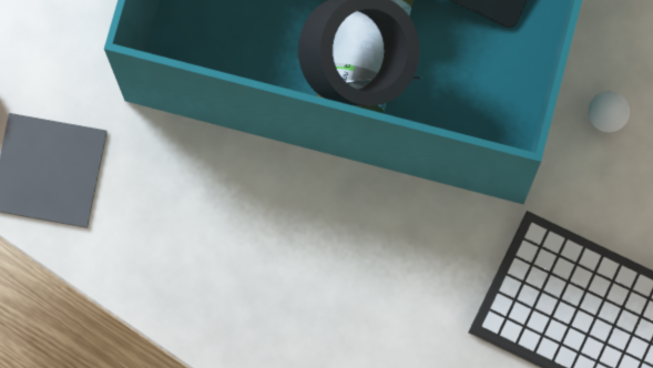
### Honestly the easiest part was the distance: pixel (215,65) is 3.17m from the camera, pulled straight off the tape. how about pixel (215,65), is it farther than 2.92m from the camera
Yes

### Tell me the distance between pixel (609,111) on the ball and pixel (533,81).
0.11m

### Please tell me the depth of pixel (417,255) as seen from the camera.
3.13m

